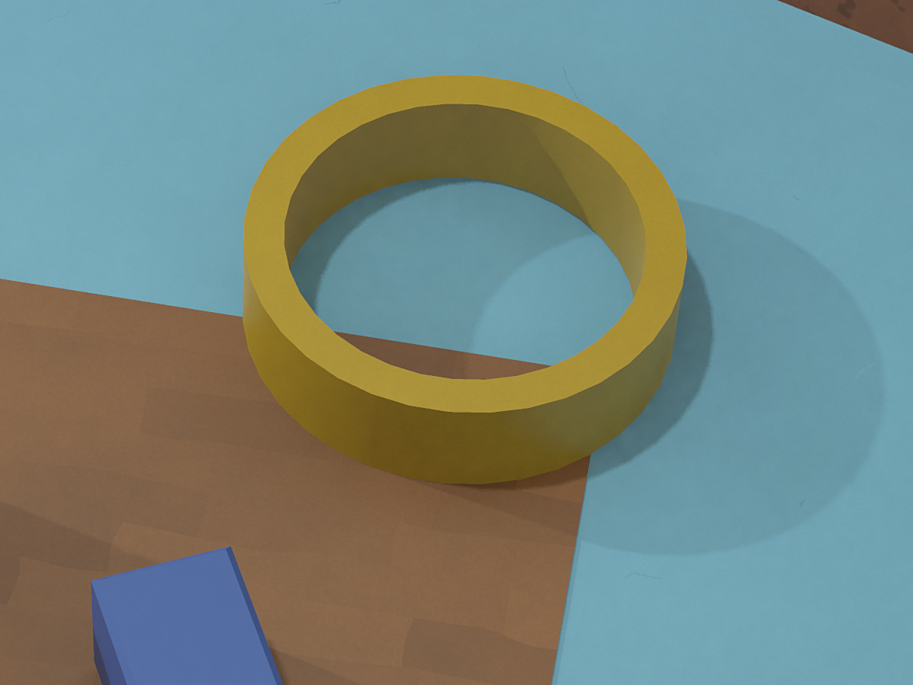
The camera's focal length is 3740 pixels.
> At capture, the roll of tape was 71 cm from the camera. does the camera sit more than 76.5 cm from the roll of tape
no
